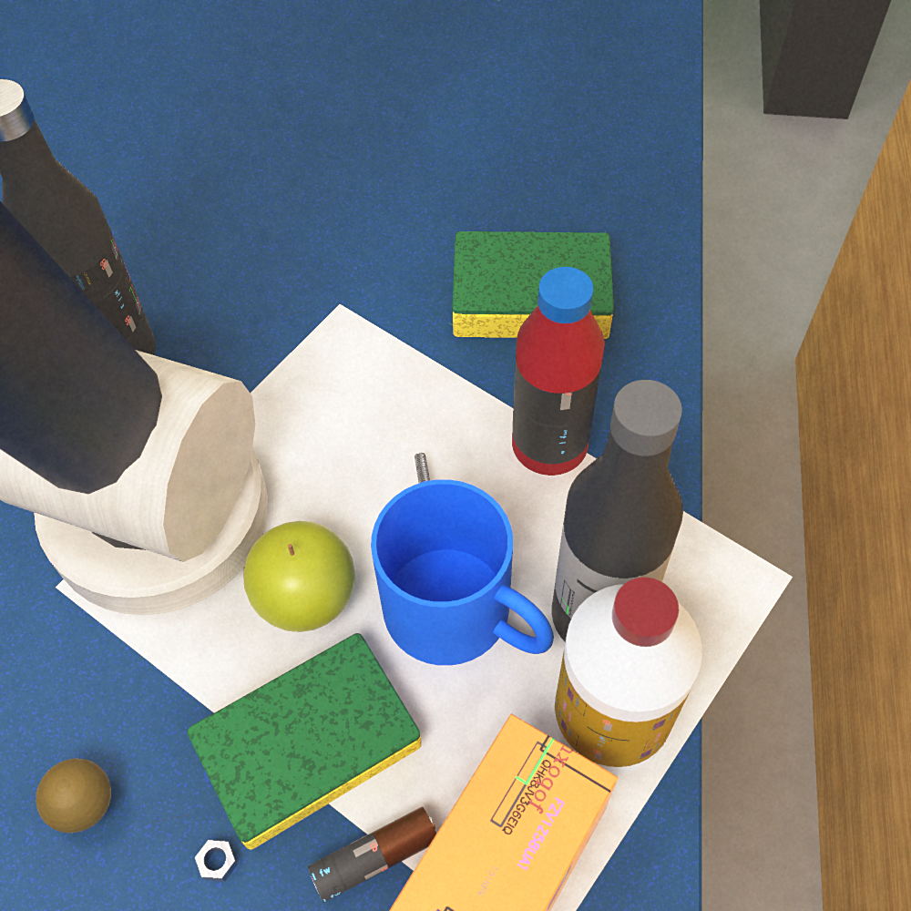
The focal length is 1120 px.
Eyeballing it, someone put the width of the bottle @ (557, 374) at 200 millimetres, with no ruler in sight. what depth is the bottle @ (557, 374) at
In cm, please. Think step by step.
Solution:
Real size ≈ 5.0 cm
Endpoints: (516, 364), (599, 377)
Apparent size = √((599 - 516)² + (377 - 364)²) = 84 px
Distance = focal length · real size / apparent size = 1120 · 5.0 / 84 = 66.7 cm
